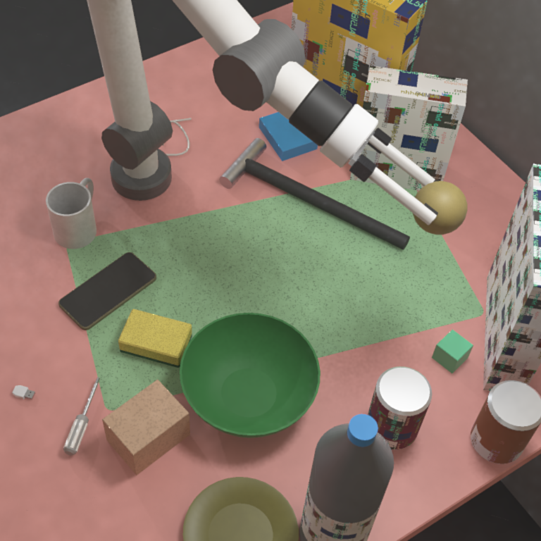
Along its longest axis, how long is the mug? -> 106 mm.
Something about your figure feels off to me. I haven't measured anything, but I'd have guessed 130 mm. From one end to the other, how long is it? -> 106 mm.
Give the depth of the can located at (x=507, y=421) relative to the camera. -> 1165 mm.
